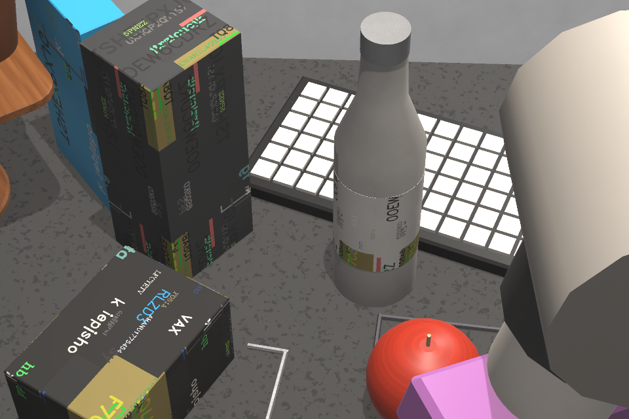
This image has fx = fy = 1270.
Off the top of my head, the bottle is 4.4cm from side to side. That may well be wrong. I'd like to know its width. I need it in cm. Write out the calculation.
Distance ≈ 81.0 cm
Opposite edges: (334, 158), (424, 160)
Apparent size = sqrt((424 - 334)^2 + (160 - 158)^2) = 90 px
Physical size = distance * apparent size / focal length = 81.0 * 90 / 1270 = 5.7 cm
